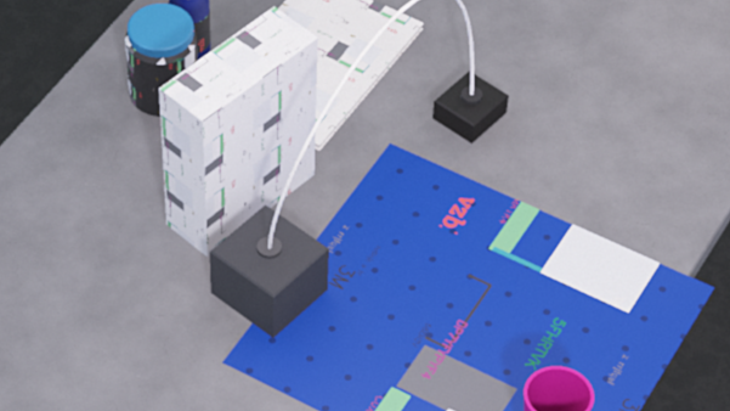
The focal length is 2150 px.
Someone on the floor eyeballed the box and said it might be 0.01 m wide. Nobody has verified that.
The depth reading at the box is 2.21 m.
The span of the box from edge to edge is 0.2 m.
